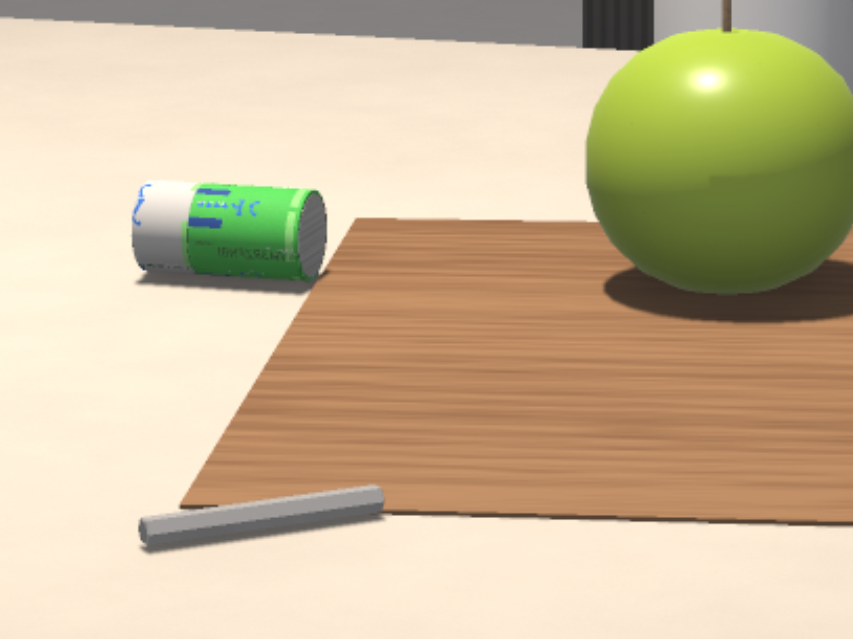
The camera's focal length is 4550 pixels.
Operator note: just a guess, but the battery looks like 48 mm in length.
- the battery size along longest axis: 55 mm
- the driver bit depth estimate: 1044 mm
